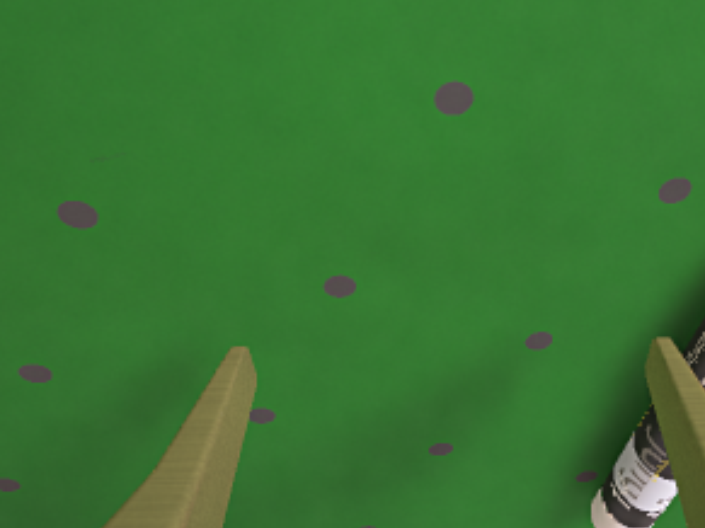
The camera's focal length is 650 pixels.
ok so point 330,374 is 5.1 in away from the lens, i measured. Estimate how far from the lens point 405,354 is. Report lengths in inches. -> 4.9 in
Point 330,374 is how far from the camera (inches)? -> 5.1 in
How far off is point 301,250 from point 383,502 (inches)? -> 3.4 in
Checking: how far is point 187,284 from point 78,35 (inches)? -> 1.7 in
